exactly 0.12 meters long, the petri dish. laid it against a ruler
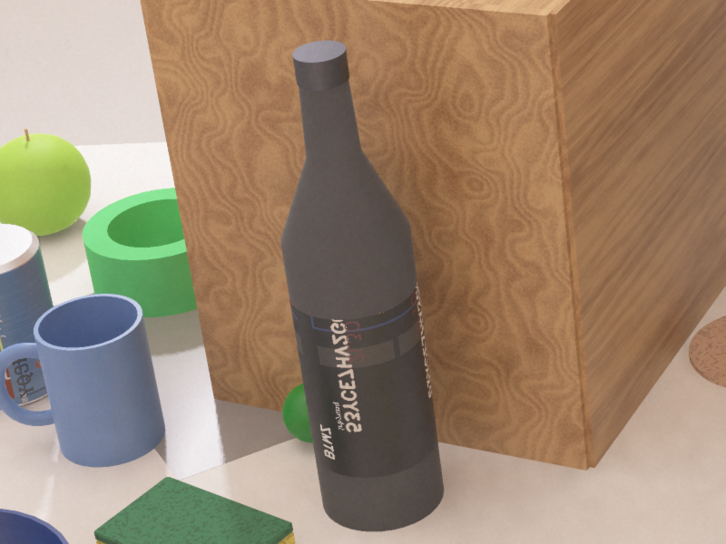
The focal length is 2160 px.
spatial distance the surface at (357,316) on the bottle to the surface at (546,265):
0.12 meters
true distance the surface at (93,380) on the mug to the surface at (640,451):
0.35 meters
